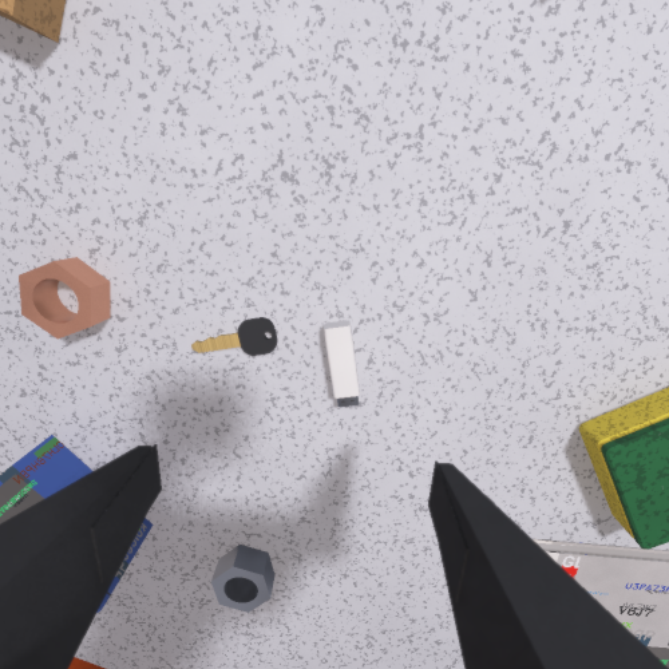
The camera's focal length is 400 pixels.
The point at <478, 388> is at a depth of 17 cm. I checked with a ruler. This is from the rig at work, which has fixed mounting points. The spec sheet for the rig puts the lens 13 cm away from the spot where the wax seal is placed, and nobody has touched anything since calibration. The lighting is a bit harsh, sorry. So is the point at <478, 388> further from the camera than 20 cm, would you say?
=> No.
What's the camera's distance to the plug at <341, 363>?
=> The depth is 16 cm.
